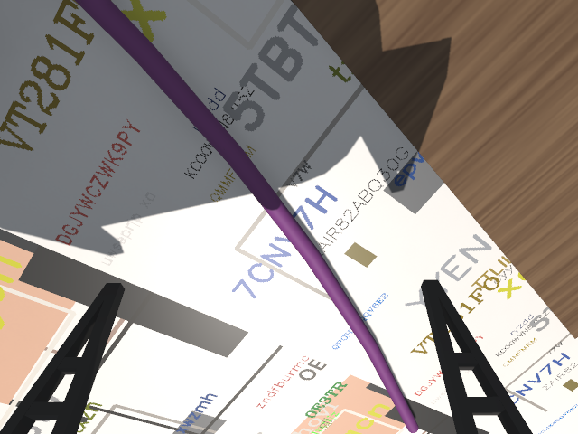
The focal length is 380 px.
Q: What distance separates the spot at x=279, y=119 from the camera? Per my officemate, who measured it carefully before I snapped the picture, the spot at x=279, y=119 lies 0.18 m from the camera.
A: 0.18 m
